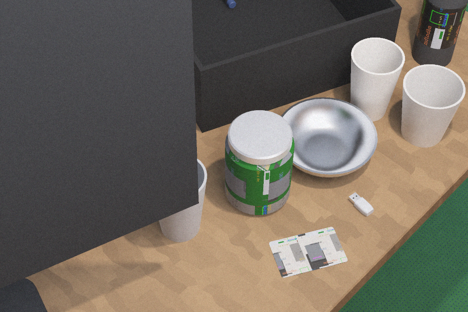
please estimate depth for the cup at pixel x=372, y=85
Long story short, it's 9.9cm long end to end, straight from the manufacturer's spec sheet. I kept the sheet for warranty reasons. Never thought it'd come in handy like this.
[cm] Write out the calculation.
True size = 9.9 cm (as stated)
Edges: (358, 107), (384, 39)
Size in the image = √((384 - 358)² + (107 - 39)²) = 73 px
Focal length ≈ 860 px
Depth = focal length × true size / size in the image = 860 × 9.9 / 73 = 116.6 cm
